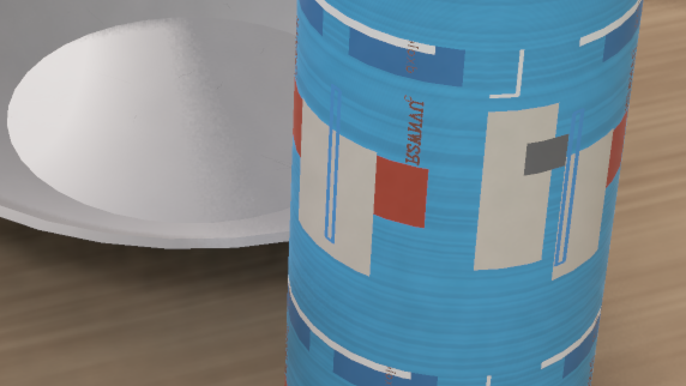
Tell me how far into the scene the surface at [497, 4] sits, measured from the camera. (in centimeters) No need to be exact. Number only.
32

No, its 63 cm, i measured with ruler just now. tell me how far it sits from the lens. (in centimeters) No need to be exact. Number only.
63

